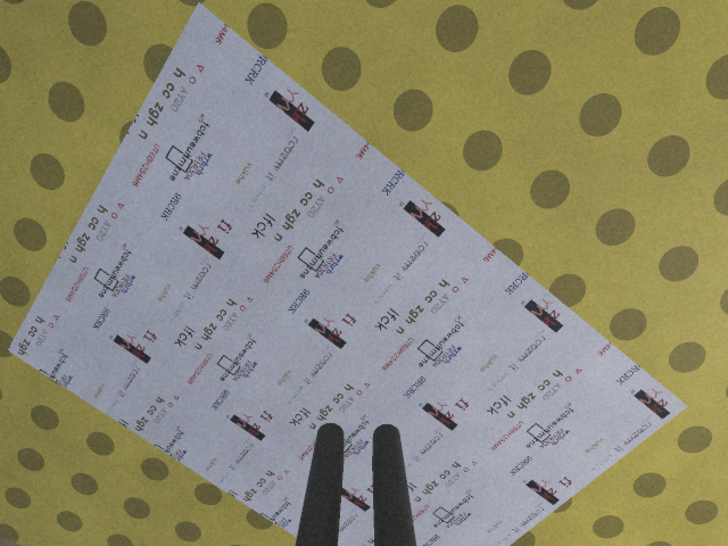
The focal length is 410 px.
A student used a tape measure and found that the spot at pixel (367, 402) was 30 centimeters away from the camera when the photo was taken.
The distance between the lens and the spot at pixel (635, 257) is 25.6 centimeters.
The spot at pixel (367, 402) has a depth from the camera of 30 centimeters.
